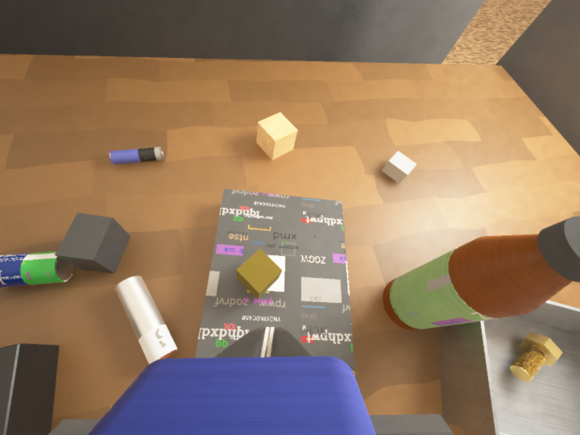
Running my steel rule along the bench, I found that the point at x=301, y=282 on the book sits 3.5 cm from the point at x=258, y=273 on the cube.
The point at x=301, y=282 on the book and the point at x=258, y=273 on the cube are 3.5 cm apart.
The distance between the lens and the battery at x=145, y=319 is 15.2 cm.
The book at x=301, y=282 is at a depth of 17.4 cm.
